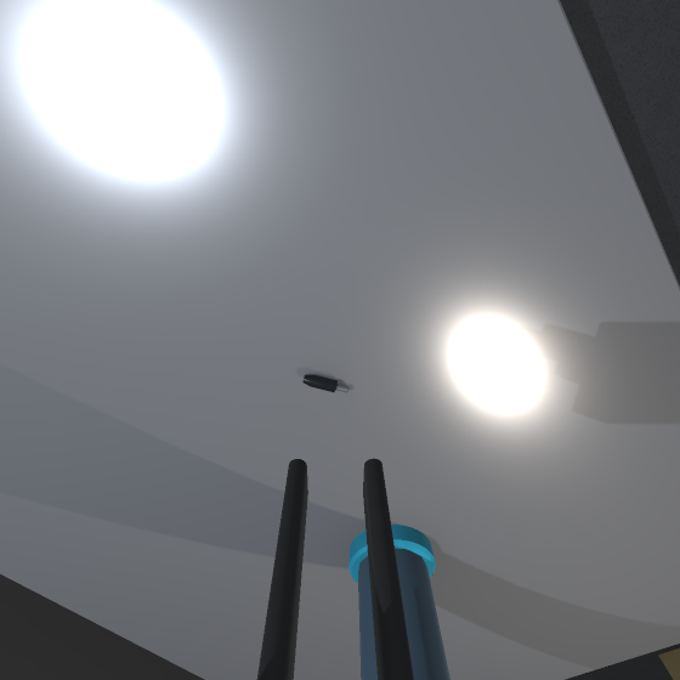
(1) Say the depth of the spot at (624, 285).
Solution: 11.1 inches
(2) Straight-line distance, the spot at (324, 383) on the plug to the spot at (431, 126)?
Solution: 7.6 inches
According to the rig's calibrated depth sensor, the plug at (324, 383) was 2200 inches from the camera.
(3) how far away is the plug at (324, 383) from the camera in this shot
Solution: I think there's been a mix-up: it looks like 12.2 inches, not 2200 inches.
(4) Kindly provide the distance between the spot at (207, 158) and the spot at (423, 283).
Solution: 6.5 inches
